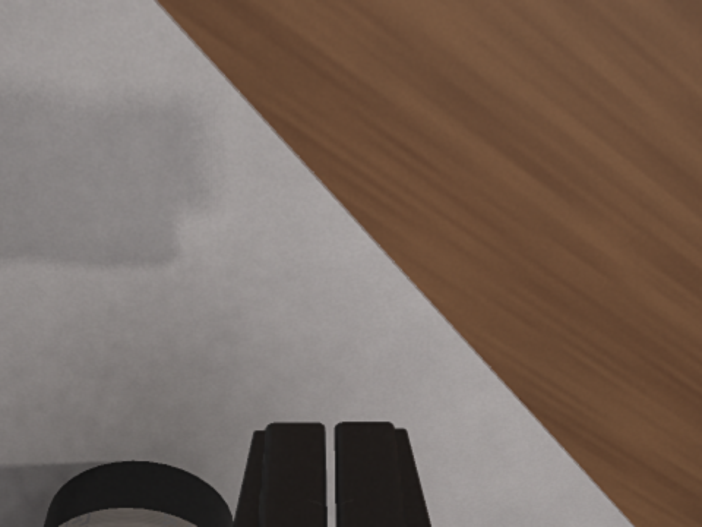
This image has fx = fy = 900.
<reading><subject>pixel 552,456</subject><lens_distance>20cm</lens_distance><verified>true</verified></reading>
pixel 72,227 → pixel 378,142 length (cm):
6
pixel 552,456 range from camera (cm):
20
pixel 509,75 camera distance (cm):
15
